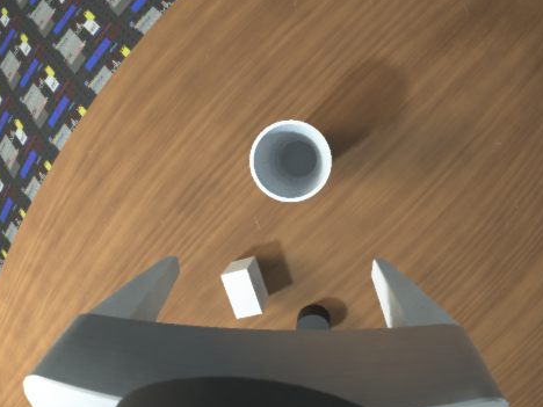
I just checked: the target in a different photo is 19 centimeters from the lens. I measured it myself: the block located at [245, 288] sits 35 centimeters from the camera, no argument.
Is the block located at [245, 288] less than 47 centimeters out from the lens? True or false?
true
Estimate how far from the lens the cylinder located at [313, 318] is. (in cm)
~36 centimeters
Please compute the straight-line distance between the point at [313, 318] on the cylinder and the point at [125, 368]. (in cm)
~31 centimeters
